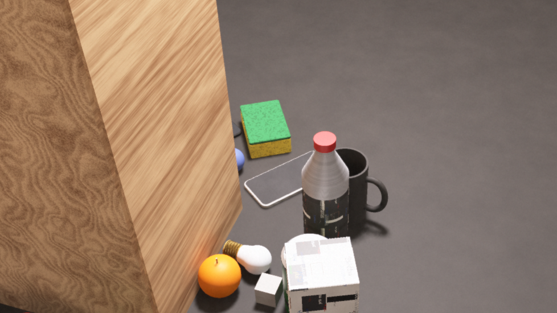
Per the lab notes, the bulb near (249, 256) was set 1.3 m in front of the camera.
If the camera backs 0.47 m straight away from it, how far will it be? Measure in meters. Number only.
1.77
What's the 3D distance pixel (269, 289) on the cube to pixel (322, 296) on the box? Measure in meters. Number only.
0.304
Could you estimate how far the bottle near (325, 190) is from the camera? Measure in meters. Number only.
1.222
